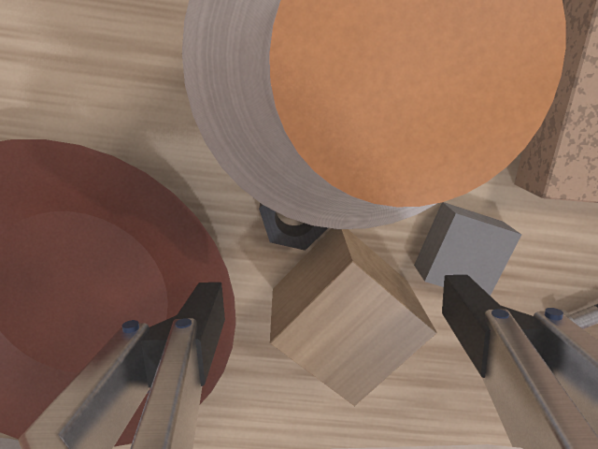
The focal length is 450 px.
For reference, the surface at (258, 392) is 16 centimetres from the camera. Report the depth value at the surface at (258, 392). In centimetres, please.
16 centimetres
